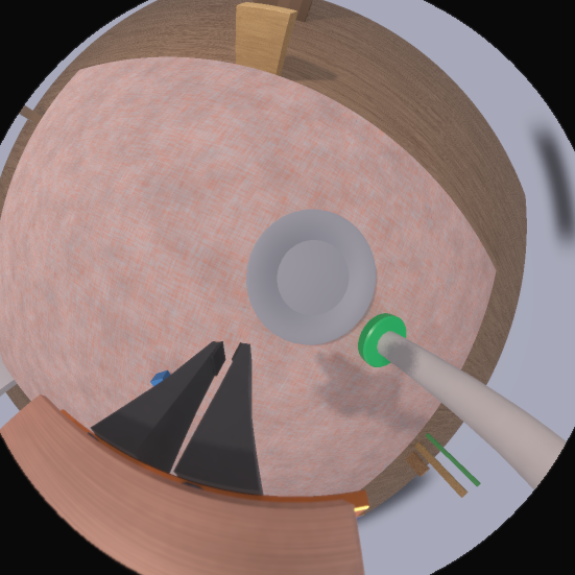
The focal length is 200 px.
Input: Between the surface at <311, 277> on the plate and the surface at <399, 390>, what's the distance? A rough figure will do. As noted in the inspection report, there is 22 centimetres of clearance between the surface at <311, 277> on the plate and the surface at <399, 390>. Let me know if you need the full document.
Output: 22 centimetres
